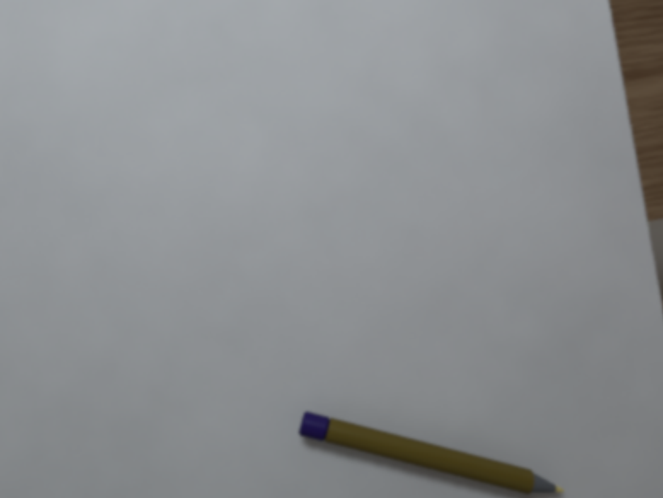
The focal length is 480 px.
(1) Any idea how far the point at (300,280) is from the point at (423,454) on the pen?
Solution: 3.3 in.
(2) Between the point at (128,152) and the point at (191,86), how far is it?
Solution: 1.5 in.
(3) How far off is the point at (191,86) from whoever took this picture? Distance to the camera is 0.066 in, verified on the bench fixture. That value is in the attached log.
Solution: About 7.9 in, going by the photo. Is 0.066 in a typo?
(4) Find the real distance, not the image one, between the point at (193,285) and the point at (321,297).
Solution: 2 in.
